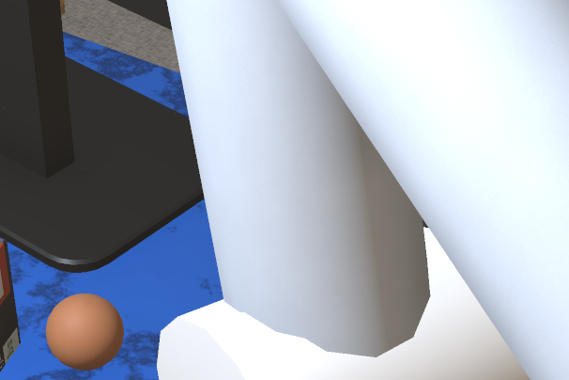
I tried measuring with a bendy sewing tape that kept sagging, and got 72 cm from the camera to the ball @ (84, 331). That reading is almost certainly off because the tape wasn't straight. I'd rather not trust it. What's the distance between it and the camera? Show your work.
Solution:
Actual size ≈ 4.1 cm
Endpoints: (46, 332), (123, 332)
Size in pixels = 123 − 46 = 77 px
Focal length ≈ 1410 px
Distance = focal length × actual size / size in pixels = 1410 × 4.1 / 77 = 75.1 cm
